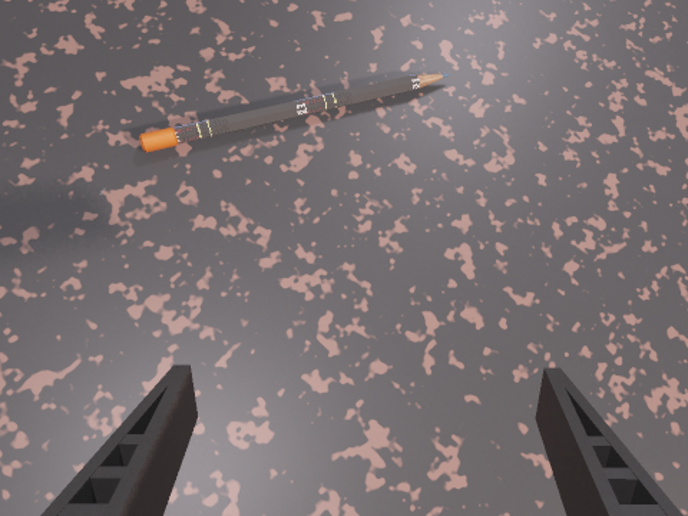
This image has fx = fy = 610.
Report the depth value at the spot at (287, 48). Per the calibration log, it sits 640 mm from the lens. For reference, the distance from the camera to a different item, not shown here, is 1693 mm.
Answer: 640 mm
